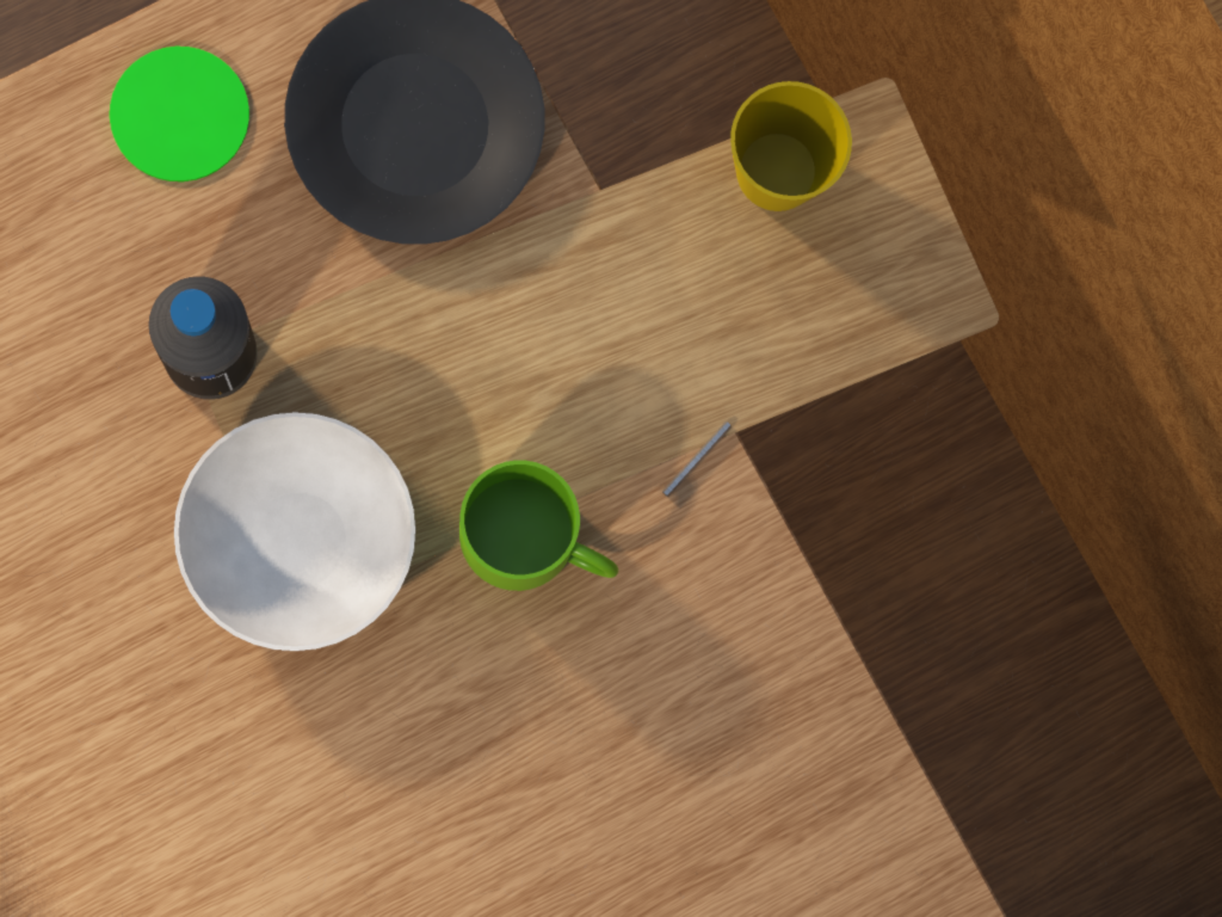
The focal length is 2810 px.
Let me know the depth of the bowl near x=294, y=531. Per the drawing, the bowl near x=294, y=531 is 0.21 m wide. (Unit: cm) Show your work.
Real span = 21.0 cm (as stated)
Endpoints: (210, 616), (379, 447)
Apparent span = √((379 − 210)² + (616 − 447)²) = 239 px
Depth = focal length × real span / apparent span = 2810 × 21.0 / 239 = 246.9 cm
